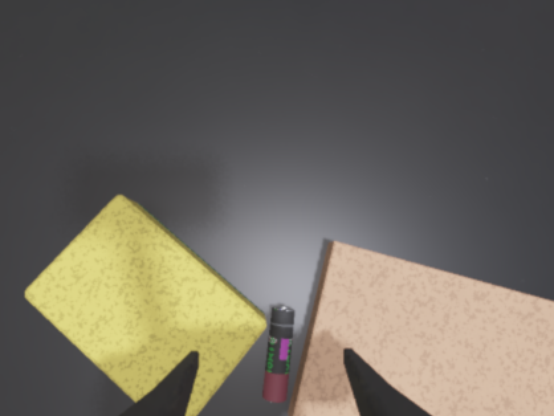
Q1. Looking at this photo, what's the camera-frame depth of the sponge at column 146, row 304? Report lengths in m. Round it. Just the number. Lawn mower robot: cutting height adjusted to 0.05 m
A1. 0.19

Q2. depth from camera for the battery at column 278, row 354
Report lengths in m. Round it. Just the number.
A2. 0.21

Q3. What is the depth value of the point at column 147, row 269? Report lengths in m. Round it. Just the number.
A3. 0.19

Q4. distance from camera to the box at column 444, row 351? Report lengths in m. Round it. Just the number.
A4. 0.21

